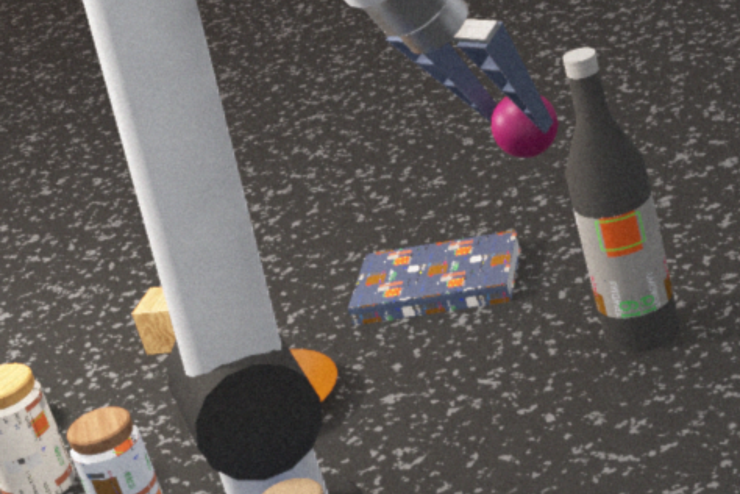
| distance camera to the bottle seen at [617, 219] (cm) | 182 |
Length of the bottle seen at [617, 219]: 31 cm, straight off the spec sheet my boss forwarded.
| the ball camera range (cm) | 164 |
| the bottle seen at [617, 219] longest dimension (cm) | 31 |
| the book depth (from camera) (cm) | 209 |
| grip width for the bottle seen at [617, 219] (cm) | 8 |
